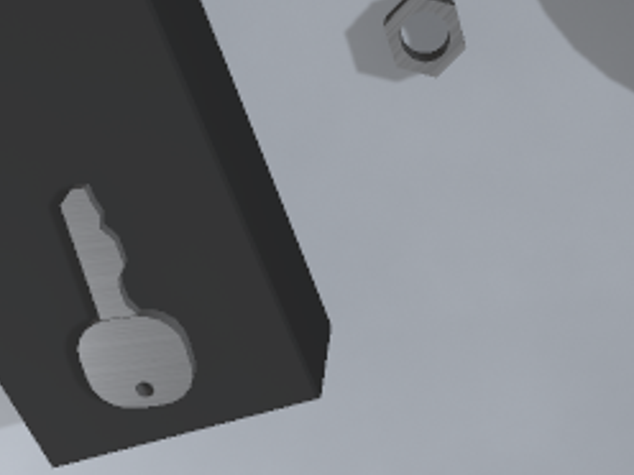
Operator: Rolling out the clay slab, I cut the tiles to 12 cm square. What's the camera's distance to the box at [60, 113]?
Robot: 19 cm
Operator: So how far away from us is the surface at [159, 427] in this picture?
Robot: 22 cm
